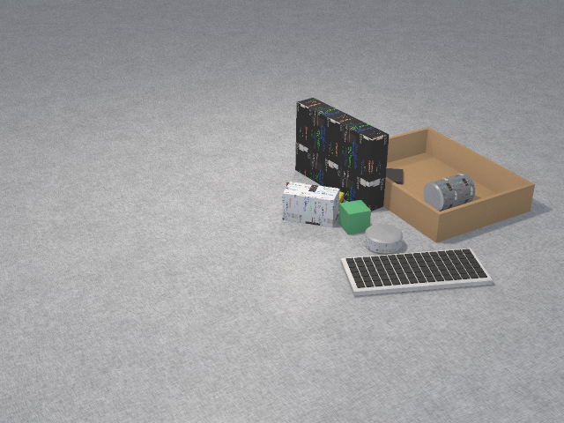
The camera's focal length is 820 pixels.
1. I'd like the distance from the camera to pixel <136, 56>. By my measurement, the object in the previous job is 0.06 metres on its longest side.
Estimated at 3.02 metres.
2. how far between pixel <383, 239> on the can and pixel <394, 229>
About 0.05 metres.
